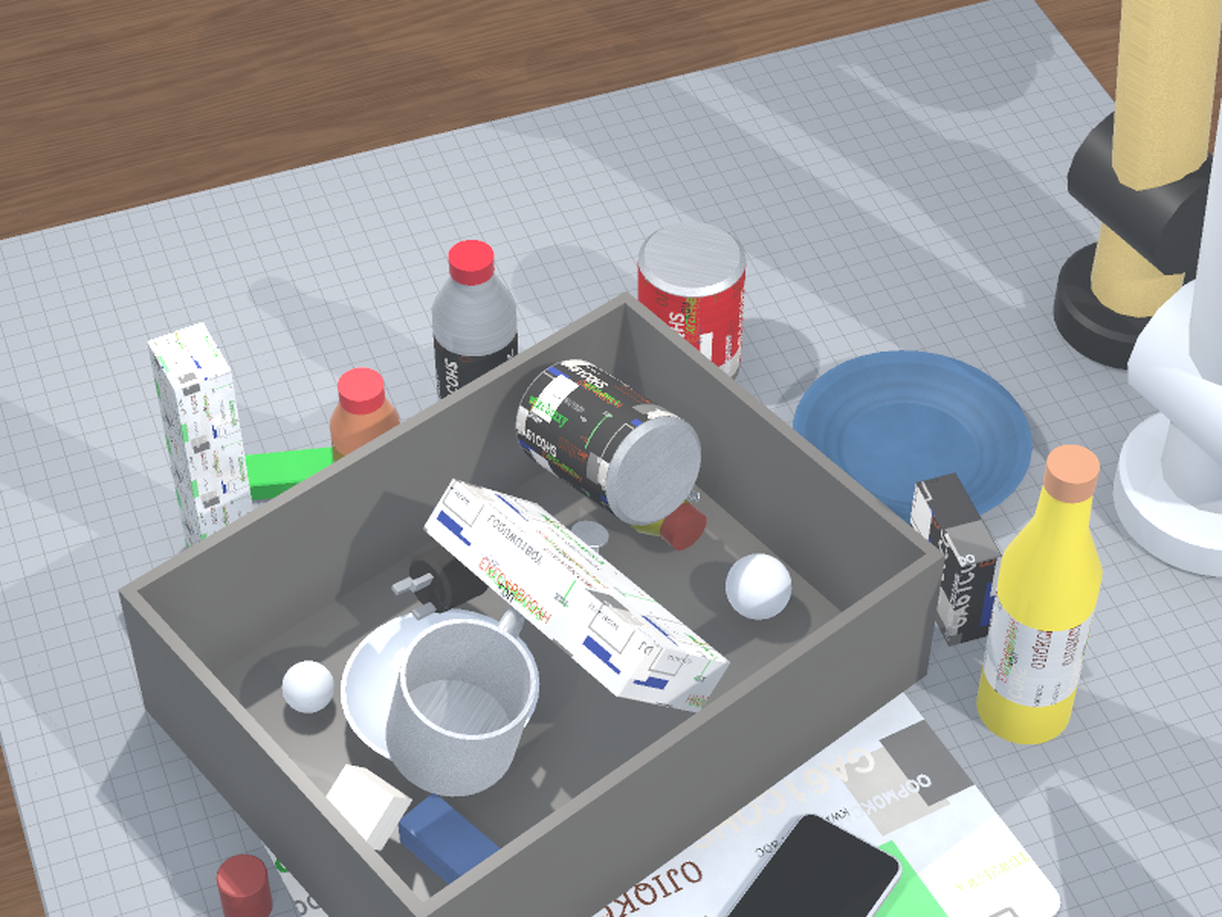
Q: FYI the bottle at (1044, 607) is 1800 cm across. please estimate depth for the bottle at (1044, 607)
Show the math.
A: 1800 cm can't be right, so I'll go by the picture.
Physical span ≈ 5.9 cm
Opposite edges: (998, 583), (1096, 605)
Apparent span = sqrt((1096 - 998)^2 + (605 - 583)^2) = 100 px
Focal length ≈ 2530 px
Depth = focal length * physical span / apparent span = 2530 * 5.9 / 100 = 149.3 cm
